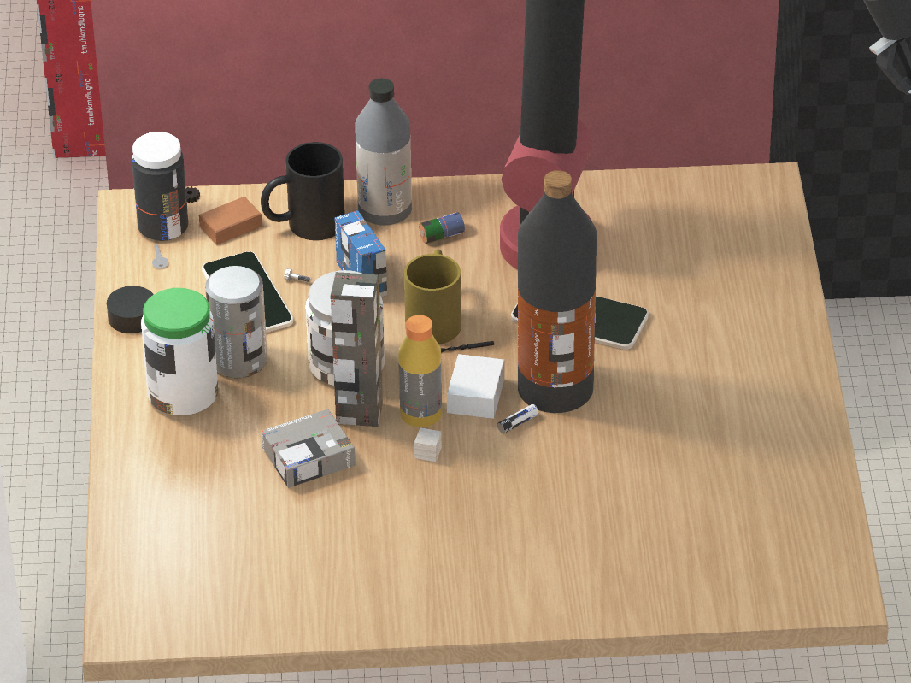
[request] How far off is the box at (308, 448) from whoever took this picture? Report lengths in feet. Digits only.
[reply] 13.3
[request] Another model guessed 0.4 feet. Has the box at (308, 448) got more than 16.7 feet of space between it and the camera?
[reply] no
